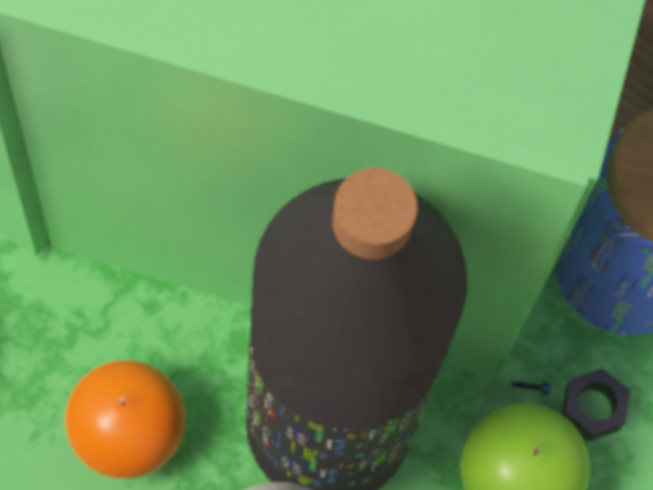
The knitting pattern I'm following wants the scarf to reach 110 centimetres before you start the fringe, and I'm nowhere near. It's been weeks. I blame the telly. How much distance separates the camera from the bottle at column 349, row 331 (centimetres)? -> The camera is 69.8 centimetres from the bottle at column 349, row 331.
